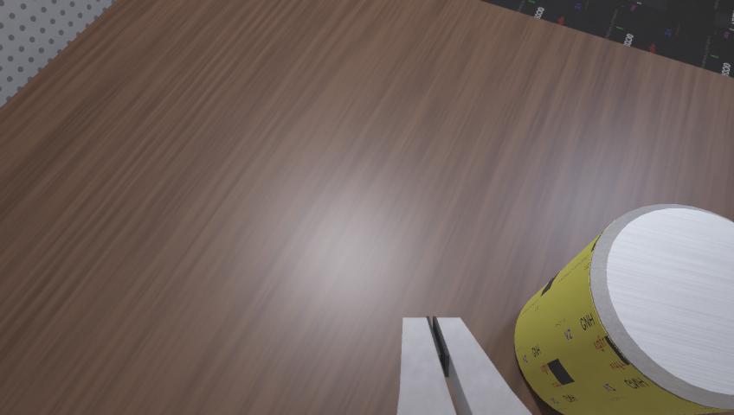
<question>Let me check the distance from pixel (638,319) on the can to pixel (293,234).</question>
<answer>0.195 m</answer>
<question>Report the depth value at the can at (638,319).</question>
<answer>0.155 m</answer>
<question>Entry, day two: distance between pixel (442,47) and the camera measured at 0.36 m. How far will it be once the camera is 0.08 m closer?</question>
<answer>0.28 m</answer>
